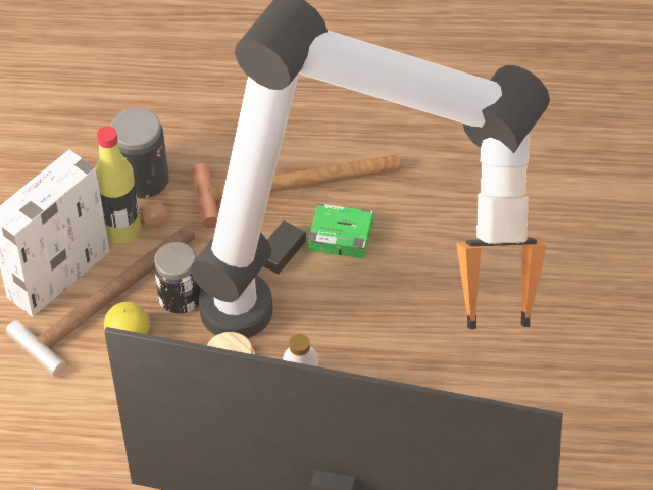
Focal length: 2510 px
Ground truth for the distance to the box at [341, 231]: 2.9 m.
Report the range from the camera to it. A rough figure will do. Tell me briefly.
That's 2.9 m.
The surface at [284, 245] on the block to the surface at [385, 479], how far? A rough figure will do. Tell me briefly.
I get 0.5 m.
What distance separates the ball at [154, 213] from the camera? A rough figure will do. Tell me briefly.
Depth: 2.9 m.
